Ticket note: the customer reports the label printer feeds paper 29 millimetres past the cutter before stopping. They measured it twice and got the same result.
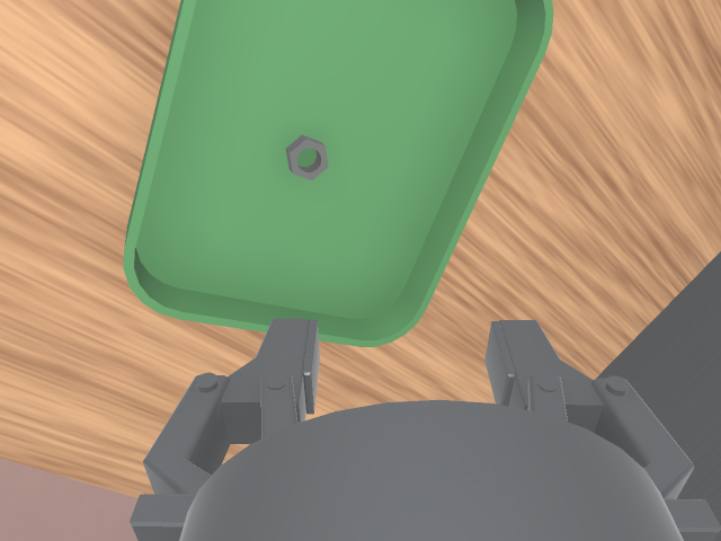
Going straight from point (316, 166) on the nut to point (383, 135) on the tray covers 42 millimetres.
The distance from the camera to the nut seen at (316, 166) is 285 millimetres.
